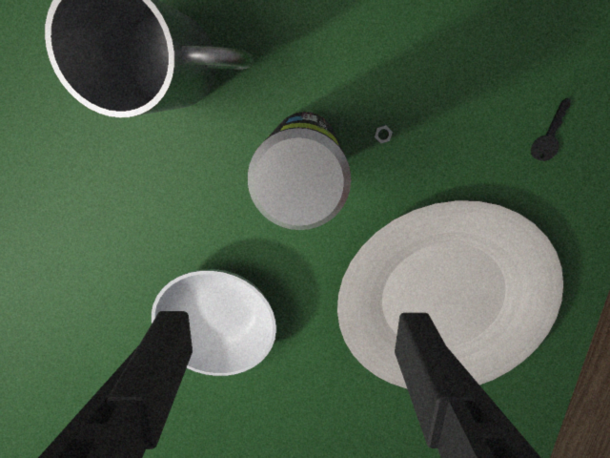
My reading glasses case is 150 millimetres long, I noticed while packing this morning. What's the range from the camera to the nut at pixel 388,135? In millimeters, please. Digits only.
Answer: 300
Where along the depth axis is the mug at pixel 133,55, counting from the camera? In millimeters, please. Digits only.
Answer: 284
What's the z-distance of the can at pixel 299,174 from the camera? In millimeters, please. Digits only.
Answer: 182
